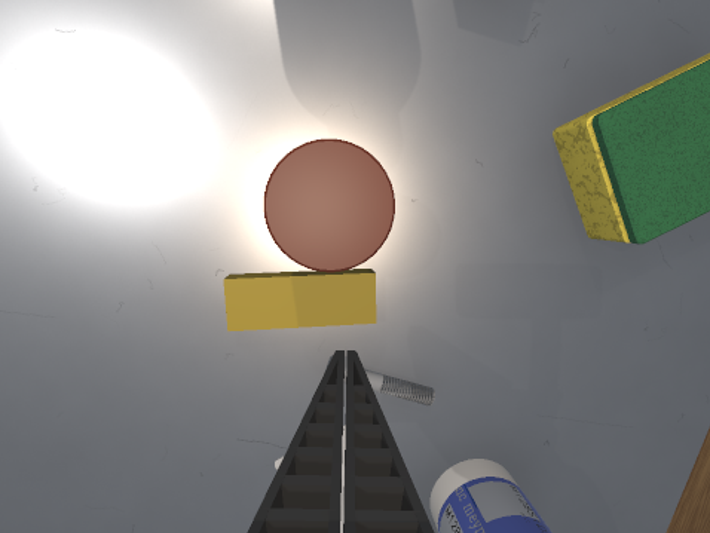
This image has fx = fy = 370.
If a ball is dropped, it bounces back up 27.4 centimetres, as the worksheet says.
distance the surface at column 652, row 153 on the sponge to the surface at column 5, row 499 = 36.1 centimetres.
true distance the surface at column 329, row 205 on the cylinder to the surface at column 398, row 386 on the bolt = 11.9 centimetres.
